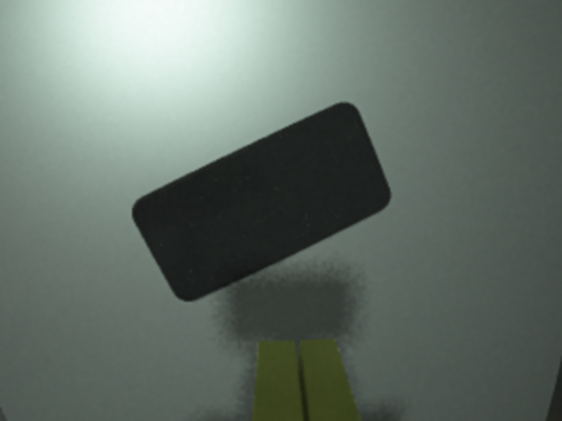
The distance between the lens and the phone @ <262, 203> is 11 in.
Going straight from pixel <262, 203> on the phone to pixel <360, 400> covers 7.3 in.
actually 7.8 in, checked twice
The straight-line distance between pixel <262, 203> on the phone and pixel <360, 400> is 7.8 in.
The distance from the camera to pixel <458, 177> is 12.9 in.
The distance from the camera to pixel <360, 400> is 14.1 in.
